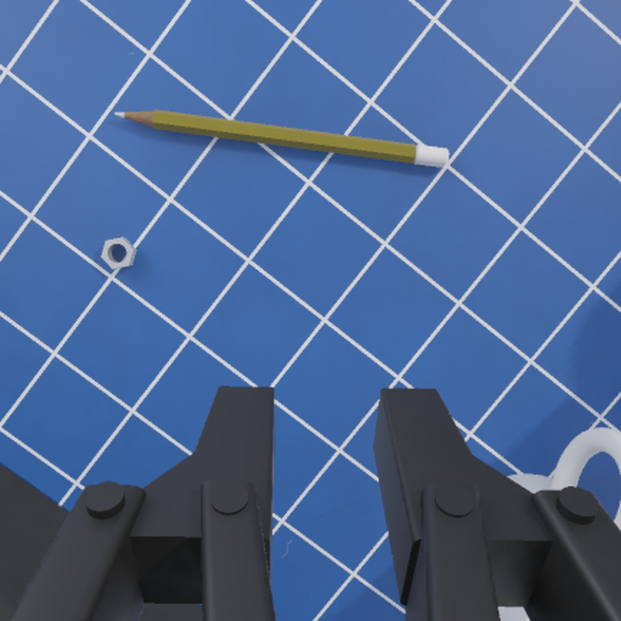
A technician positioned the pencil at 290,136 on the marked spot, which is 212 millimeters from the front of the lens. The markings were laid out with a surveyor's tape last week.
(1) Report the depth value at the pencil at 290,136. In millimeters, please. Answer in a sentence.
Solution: The distance from the camera to the pencil at 290,136 is 212 millimeters.
